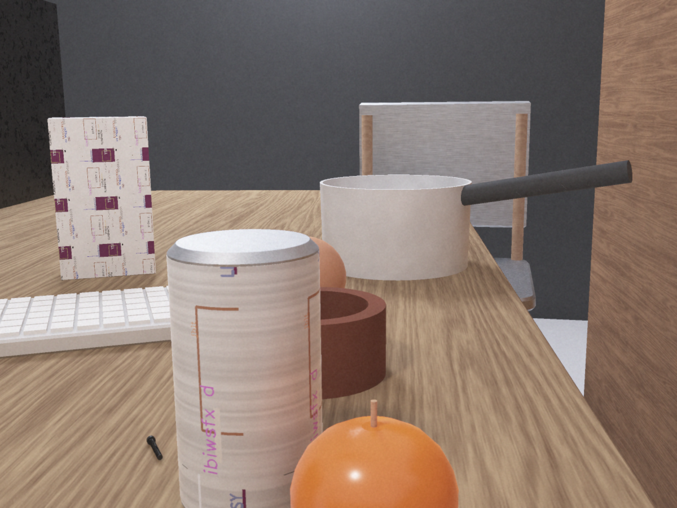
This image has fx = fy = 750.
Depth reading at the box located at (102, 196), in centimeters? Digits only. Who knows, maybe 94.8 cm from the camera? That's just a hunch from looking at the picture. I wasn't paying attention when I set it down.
79.6
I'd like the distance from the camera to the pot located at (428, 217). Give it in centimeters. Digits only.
77.4
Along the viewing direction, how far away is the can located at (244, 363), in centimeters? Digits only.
30.5
